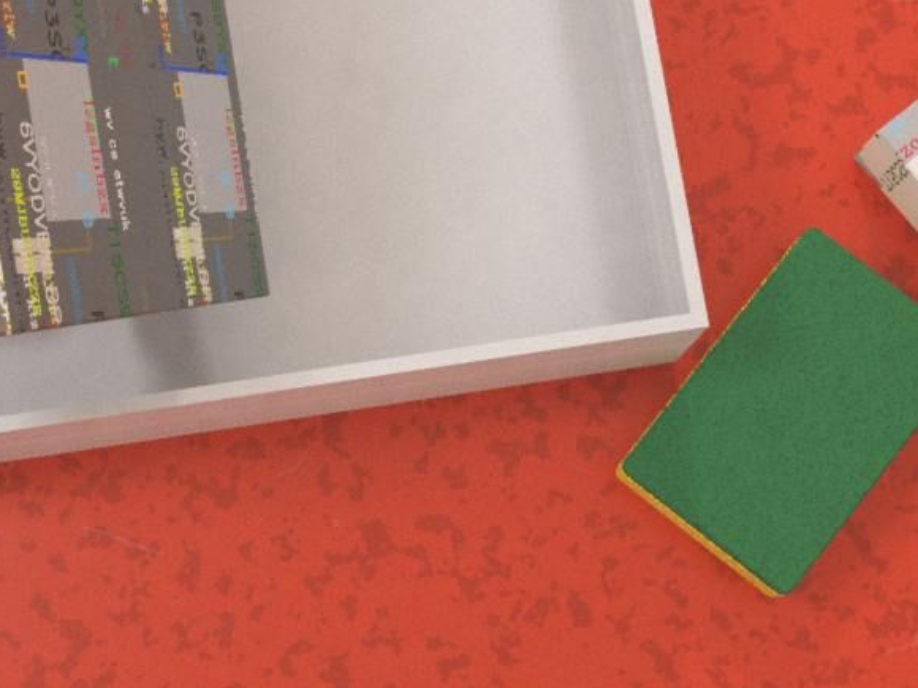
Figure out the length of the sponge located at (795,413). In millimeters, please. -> 111 mm.
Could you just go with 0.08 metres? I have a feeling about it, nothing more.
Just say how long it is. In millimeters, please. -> 111 mm.
